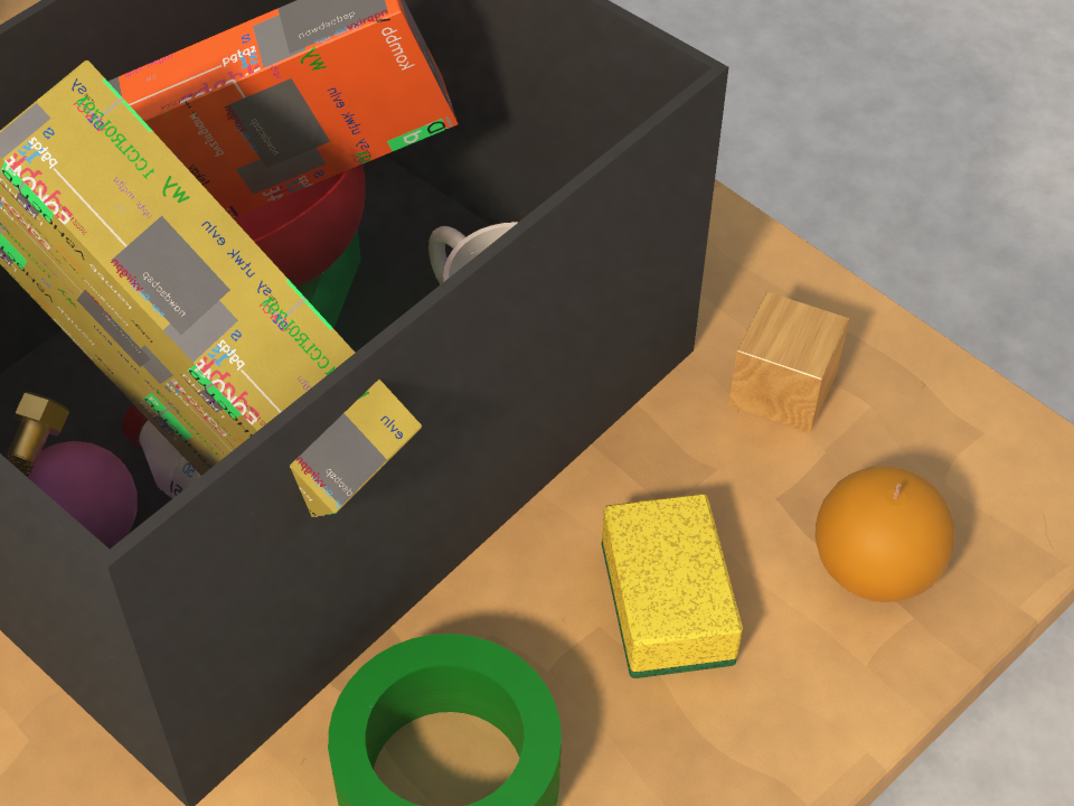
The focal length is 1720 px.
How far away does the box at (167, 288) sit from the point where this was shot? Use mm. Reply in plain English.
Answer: Roughly 734 millimetres from the viewpoint.
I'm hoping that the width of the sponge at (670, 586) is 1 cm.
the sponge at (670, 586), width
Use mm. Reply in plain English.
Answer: It measures about 61 millimetres.
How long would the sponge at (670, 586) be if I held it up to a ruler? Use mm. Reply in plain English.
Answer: About 93 millimetres, I think.
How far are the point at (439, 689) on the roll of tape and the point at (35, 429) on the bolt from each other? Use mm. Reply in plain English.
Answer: ~250 millimetres
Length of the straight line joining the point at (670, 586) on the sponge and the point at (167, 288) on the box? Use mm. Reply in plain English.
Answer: ~312 millimetres
